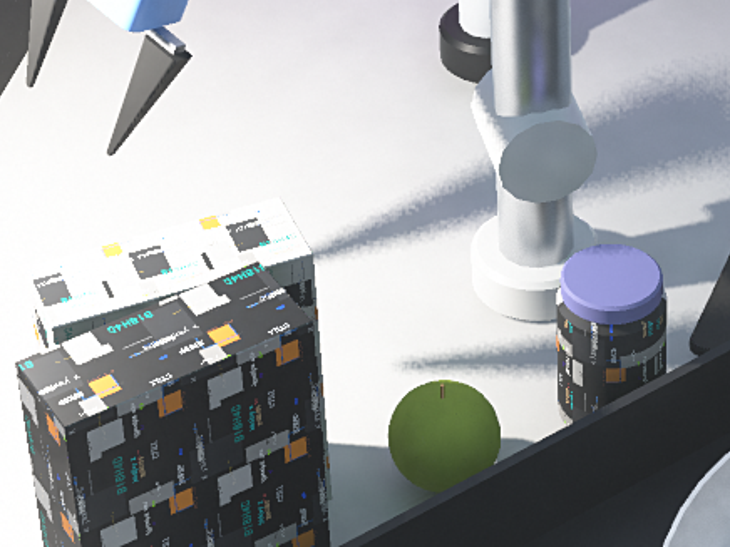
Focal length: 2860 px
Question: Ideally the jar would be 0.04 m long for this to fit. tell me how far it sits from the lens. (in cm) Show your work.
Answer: Real span ≈ 9.8 cm
Edges: (611, 245), (611, 400)
Apparent span = 400 − 245 = 155 px
Depth = focal length × real span ÷ apparent span = 2860 × 9.8 ÷ 155 = 180.8 cm
